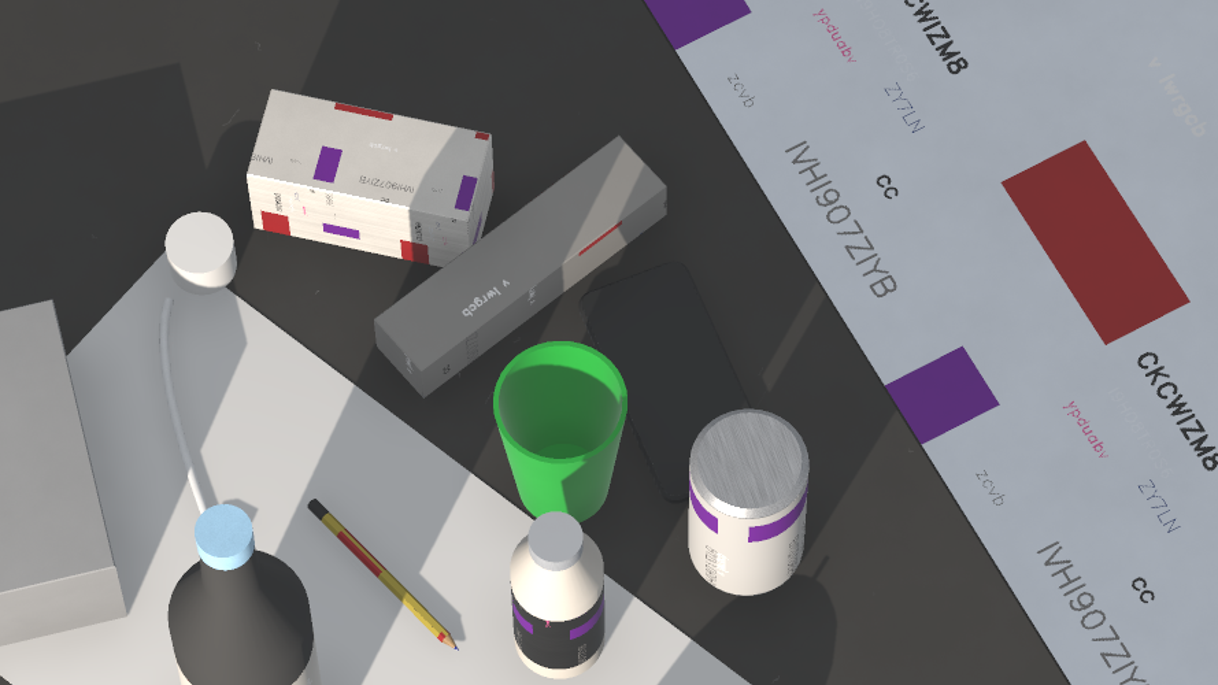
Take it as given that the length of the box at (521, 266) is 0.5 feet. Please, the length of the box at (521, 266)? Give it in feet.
0.5 feet, as you mentioned.
